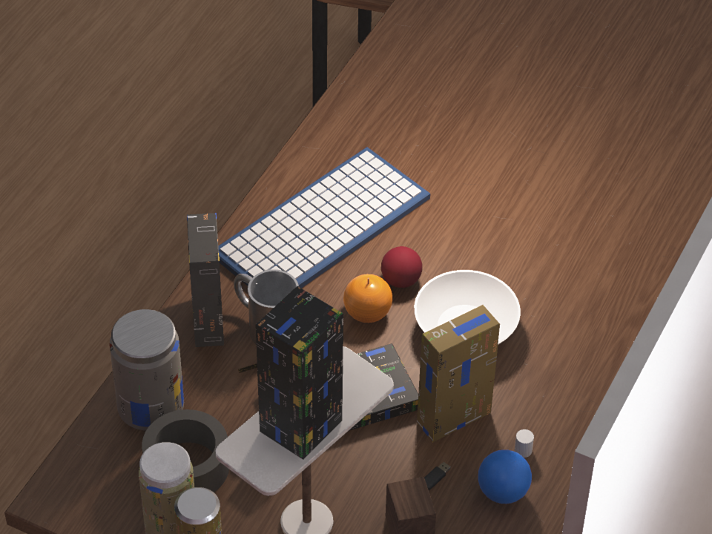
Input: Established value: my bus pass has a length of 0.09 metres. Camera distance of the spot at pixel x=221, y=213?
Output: approximately 3.85 metres
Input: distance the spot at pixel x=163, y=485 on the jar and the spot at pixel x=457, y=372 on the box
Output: approximately 0.4 metres
